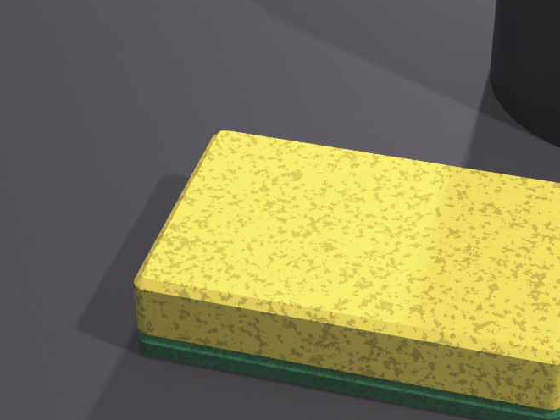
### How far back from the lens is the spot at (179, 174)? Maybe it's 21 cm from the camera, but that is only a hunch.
44.7 cm.

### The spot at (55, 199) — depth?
About 43.8 cm.

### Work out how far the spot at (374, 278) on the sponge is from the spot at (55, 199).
About 10.8 cm, straight-line.

